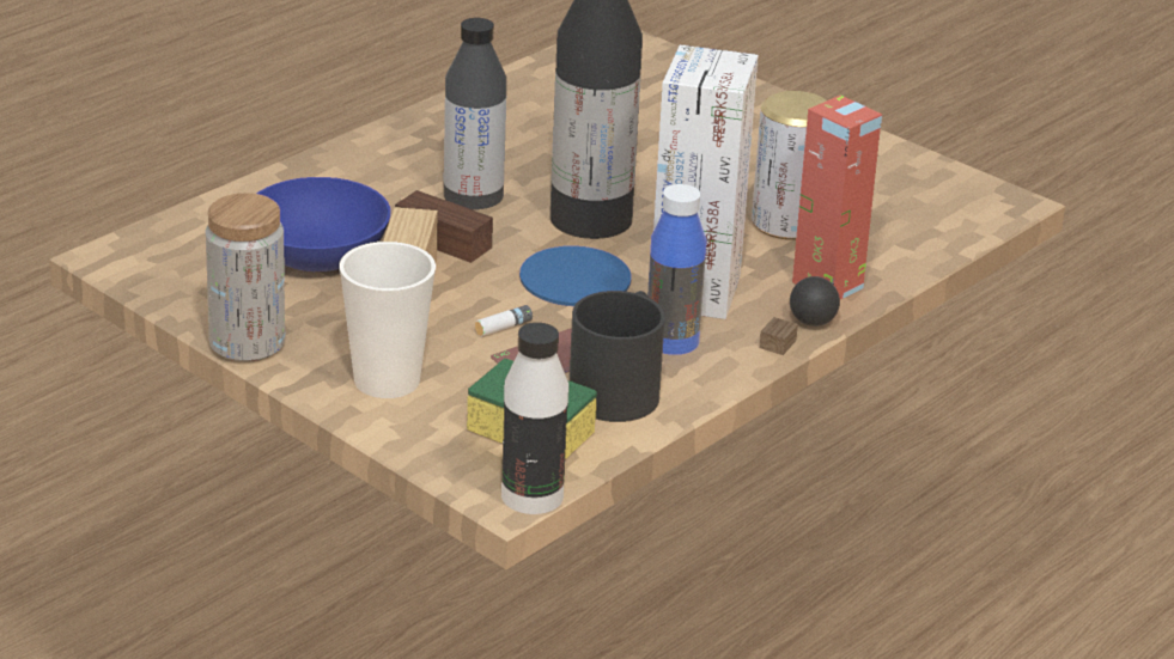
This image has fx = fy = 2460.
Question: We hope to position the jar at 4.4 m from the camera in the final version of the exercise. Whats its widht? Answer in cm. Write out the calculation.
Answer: Distance from the camera ≈ 199.6 cm
Opposite edges: (208, 278), (284, 276)
Size in pixels = √((284 - 208)² + (278 - 276)²) = 76 px
Real size = distance from the camera · size in pixels / focal length = 199.6 · 76 / 2460 = 6.2 cm
